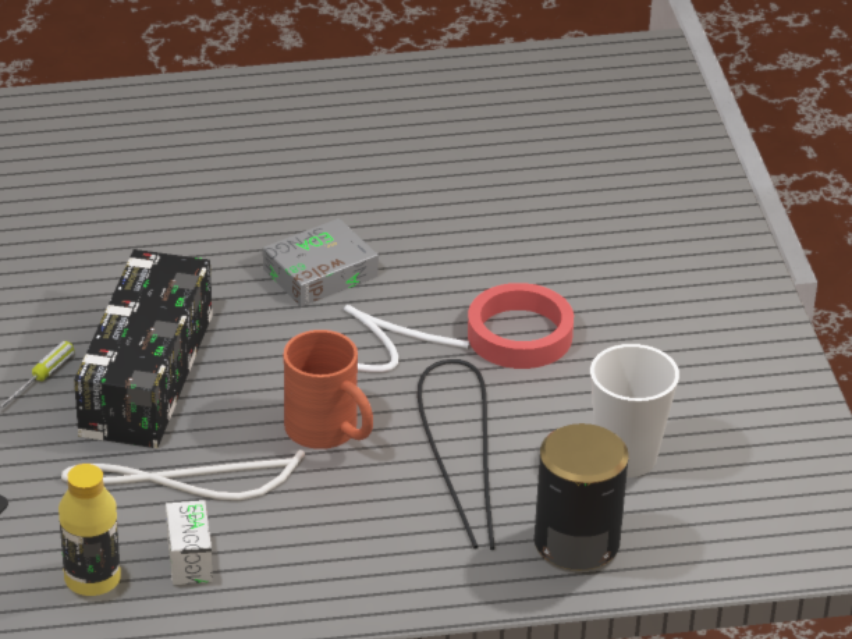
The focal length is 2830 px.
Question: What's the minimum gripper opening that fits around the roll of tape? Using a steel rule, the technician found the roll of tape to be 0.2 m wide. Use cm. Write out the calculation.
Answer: Physical size ≈ 20.0 cm, as given
No estimate is needed, so the answer is 20.0 cm.
